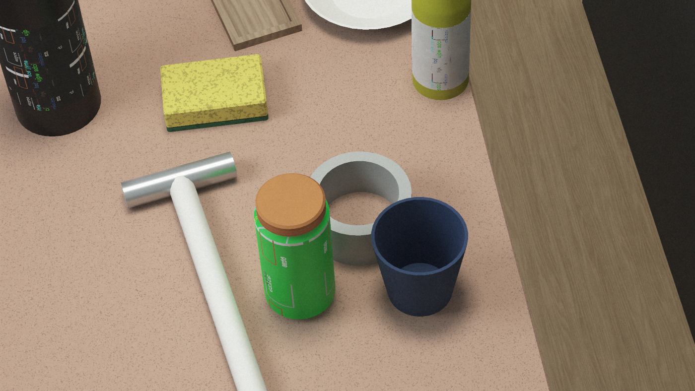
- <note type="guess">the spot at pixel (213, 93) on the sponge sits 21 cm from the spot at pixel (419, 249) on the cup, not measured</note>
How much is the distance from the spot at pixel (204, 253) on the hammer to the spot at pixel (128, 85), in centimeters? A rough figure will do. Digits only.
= 25
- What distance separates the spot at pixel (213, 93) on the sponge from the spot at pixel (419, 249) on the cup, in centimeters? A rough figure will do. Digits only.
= 28
